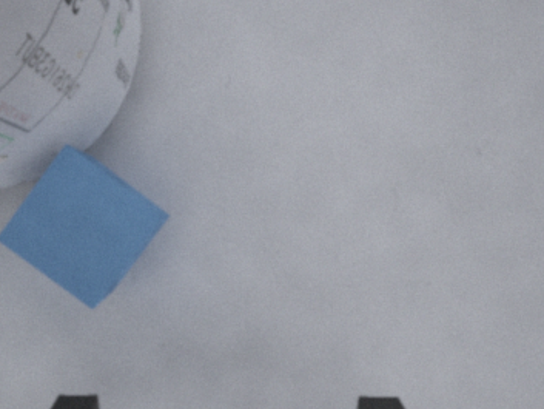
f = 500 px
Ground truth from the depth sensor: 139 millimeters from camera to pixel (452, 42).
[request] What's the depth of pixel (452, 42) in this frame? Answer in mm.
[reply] 139 millimeters
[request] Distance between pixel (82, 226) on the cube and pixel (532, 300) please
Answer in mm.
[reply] 119 millimeters
